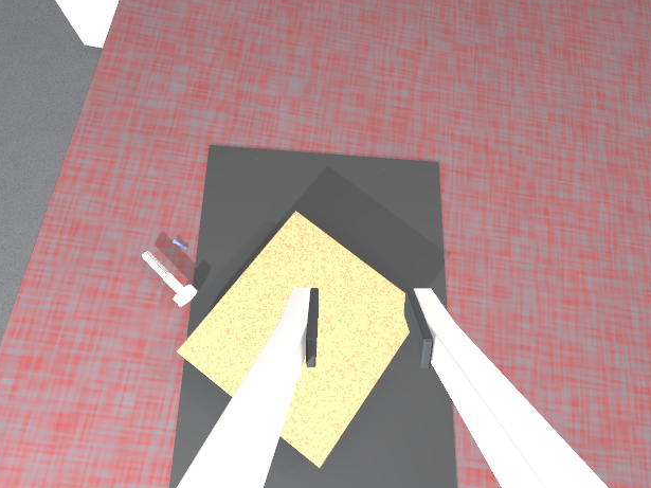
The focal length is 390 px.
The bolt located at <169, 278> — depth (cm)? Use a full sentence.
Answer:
Relative to the camera, the bolt located at <169, 278> sits at a depth of 41.8 cm.
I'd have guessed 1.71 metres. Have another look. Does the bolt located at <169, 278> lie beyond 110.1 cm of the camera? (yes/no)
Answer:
No.
